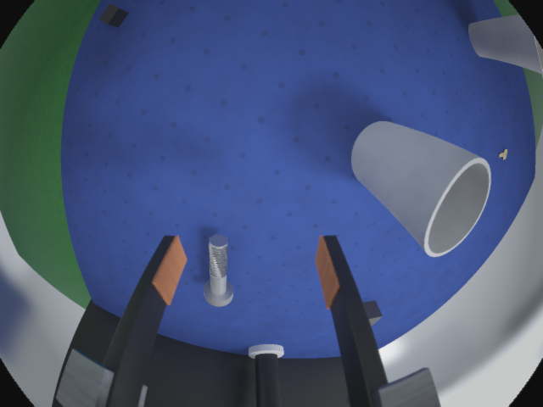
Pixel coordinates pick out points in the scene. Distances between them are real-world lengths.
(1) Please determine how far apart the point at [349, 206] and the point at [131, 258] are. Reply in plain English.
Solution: The straight-line distance between the point at [349, 206] and the point at [131, 258] is 28.9 centimeters.
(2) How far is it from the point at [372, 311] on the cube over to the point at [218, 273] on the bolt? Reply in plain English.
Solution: Straight-line distance, the point at [372, 311] on the cube to the point at [218, 273] on the bolt: 29.4 centimeters.
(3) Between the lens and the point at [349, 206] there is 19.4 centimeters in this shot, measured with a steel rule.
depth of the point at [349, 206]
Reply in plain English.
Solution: The distance from the camera to the point at [349, 206] is 19.4 centimeters.
